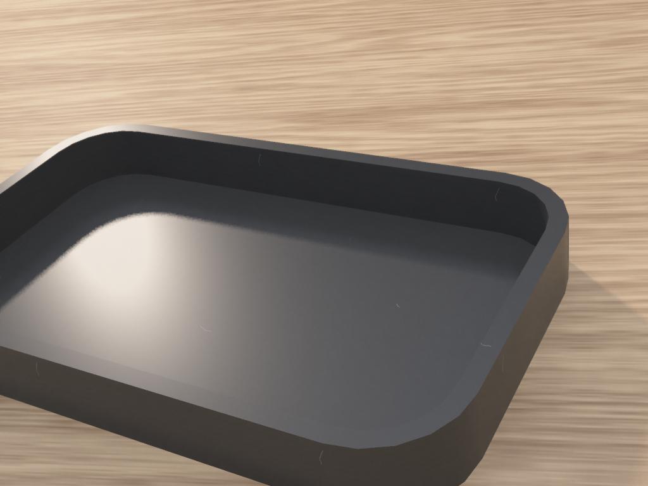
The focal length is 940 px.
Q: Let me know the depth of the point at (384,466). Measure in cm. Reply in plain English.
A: The point at (384,466) sits about 24.3 centimeters away.
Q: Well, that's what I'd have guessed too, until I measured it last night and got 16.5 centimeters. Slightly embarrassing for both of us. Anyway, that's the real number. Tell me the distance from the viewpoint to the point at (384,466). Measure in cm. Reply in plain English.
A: You said it's 16.5 centimeters.
